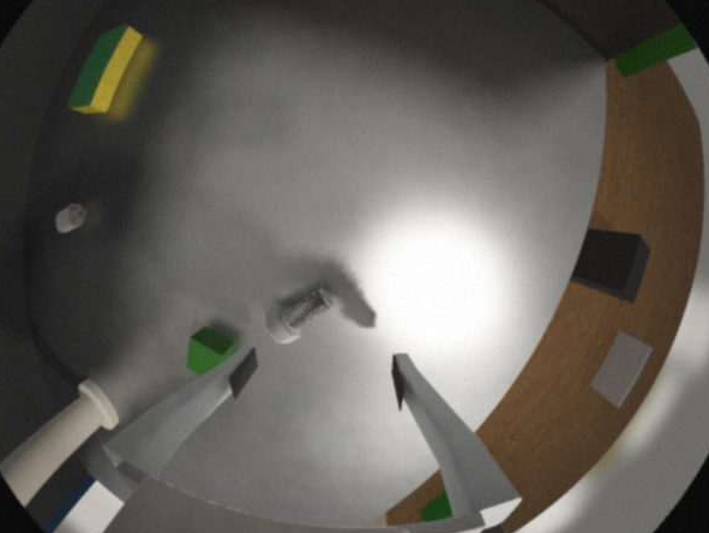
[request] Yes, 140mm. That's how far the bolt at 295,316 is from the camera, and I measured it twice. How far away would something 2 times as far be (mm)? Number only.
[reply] 280
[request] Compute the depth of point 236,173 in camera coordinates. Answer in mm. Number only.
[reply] 141
